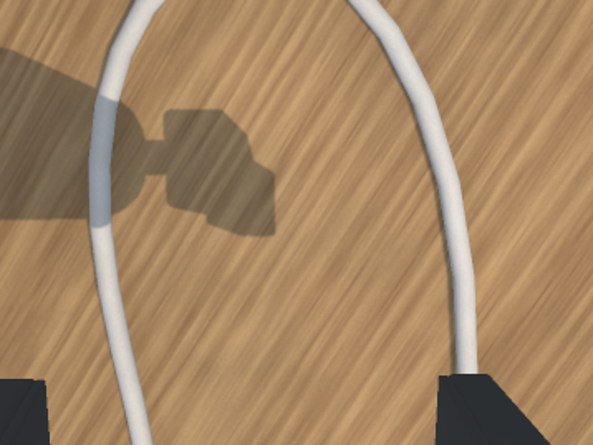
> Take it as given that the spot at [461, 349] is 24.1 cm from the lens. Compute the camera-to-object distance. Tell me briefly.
It's 24.1 cm.
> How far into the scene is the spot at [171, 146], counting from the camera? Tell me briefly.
The camera is 22 cm from the spot at [171, 146].
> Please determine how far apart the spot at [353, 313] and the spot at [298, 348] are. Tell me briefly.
2.3 cm
